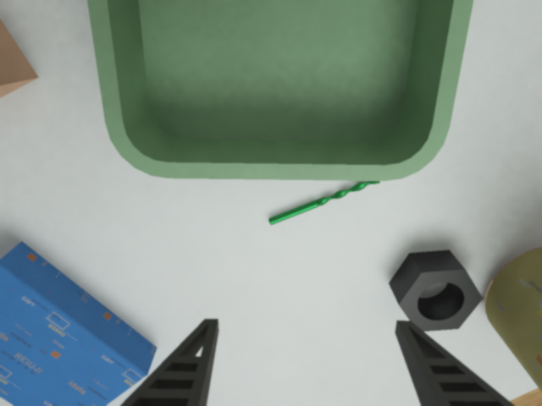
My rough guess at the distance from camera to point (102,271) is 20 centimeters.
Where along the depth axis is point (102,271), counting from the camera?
23 centimeters
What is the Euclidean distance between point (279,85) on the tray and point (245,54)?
2 centimeters
